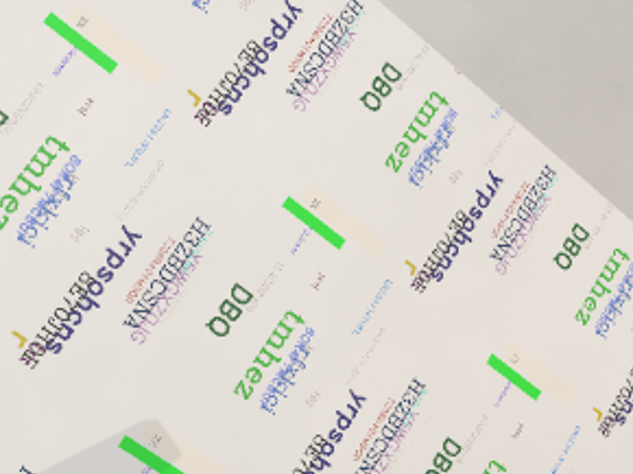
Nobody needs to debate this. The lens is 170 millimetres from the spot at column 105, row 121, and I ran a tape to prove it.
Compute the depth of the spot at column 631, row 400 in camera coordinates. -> 211 millimetres
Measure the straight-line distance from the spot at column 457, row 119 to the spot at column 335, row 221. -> 40 millimetres
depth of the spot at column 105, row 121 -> 170 millimetres
